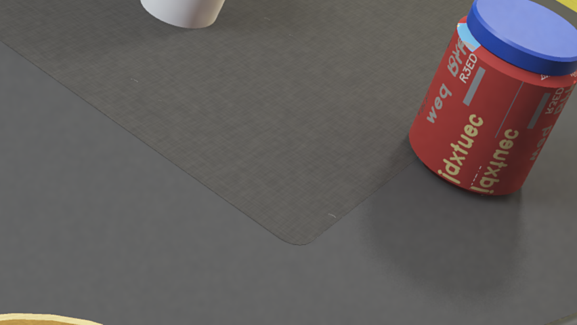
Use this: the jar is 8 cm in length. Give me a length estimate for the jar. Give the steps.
True size ~ 8.0 cm (your figure)
No estimate is needed, so the answer is 8.0 cm.
